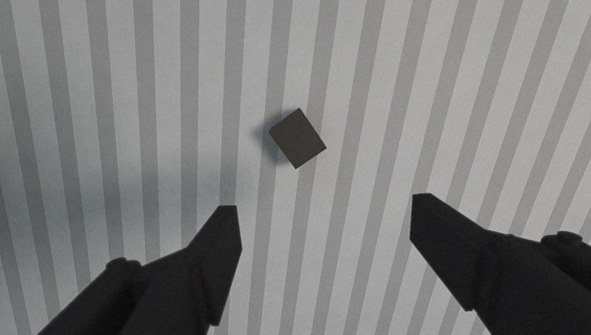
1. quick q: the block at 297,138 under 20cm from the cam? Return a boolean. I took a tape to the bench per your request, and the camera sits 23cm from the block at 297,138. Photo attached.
false
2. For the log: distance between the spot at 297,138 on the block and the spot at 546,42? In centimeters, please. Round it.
23cm
